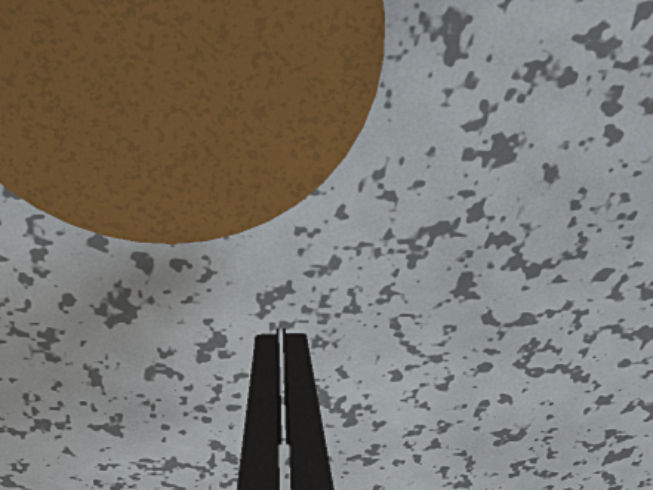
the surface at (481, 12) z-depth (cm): 14
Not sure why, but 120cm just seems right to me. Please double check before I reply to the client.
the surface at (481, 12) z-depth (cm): 14
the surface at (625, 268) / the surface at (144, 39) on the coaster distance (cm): 15
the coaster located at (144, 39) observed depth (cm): 13
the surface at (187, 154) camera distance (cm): 15
